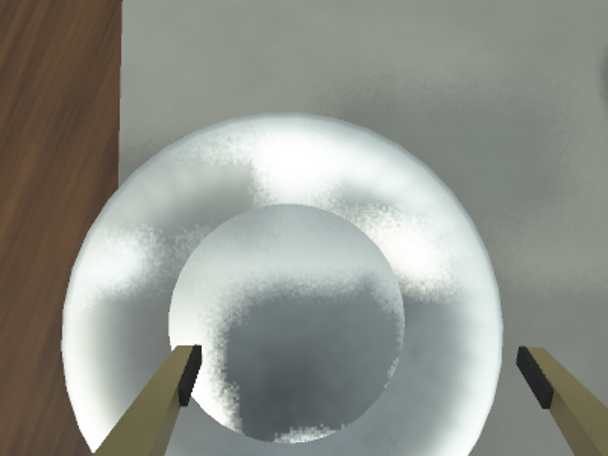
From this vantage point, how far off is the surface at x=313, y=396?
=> Around 8.7 in.
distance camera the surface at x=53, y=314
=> Depth: 8.9 in.
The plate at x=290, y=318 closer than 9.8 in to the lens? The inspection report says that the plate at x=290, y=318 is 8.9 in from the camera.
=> Yes
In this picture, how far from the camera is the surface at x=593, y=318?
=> That's 9.4 in.
